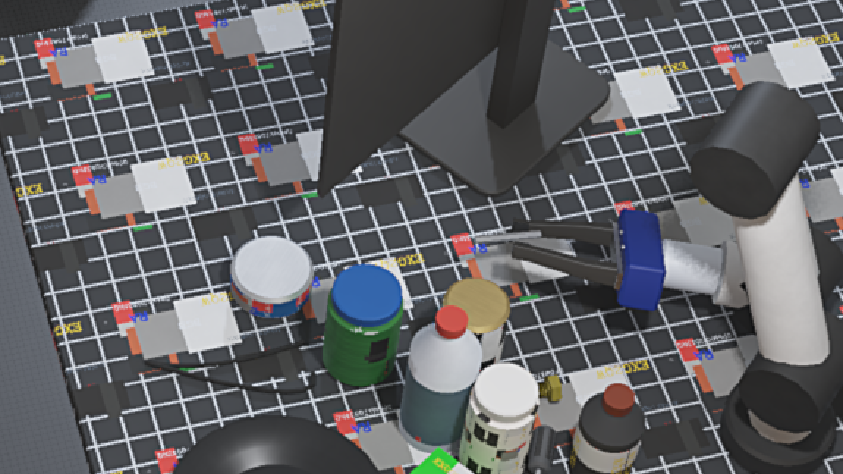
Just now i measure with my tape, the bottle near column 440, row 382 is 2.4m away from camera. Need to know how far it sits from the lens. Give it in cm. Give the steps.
Depth ≈ 240.0 cm (from the question)
No estimate is needed, so the answer is 240.0 cm.
